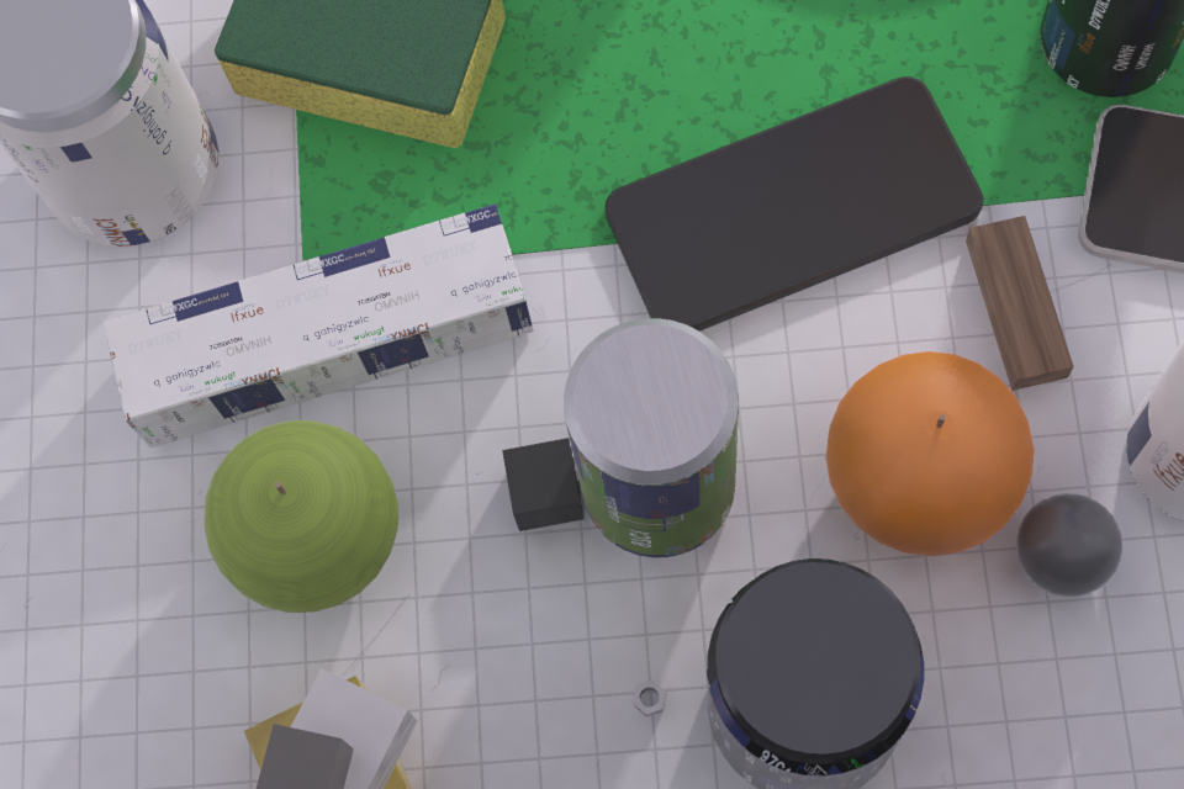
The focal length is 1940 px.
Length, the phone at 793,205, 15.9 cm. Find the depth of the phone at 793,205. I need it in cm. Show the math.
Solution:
Real size = 15.9 cm (given)
Edge pixels: (629, 271), (955, 141)
Size in pixels = √((955 − 629)² + (271 − 141)²) = 351 px
Distance = focal length × real size / size in pixels = 1940 × 15.9 / 351 = 87.9 cm
